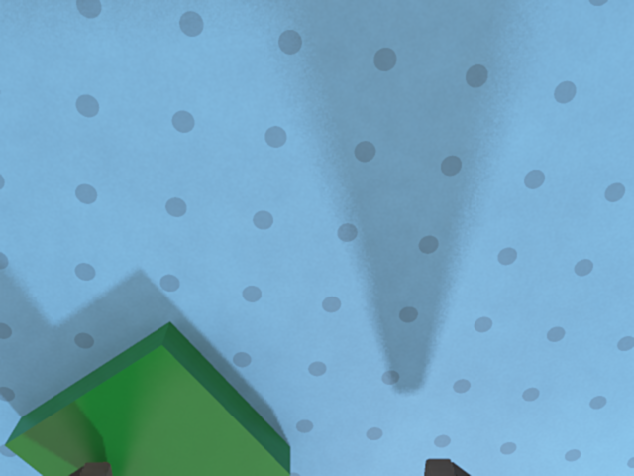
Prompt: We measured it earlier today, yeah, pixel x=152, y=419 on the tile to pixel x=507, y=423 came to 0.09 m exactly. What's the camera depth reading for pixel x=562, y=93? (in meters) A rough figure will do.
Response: 0.11 m

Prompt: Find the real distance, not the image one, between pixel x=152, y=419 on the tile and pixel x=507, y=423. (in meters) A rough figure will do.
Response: 0.09 m

